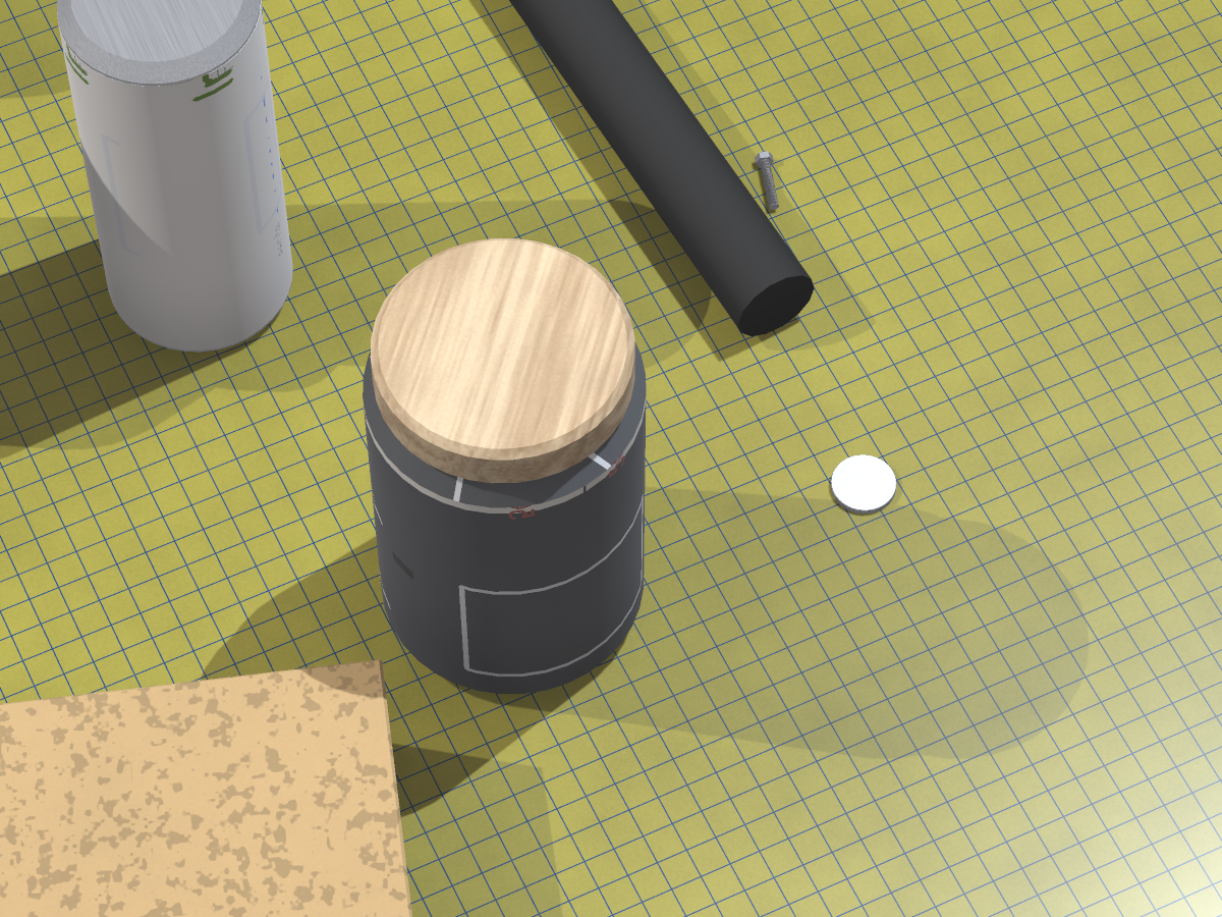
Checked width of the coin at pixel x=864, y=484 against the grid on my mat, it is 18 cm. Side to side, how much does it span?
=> 18 cm can't be right. It looks like about 18 mm.
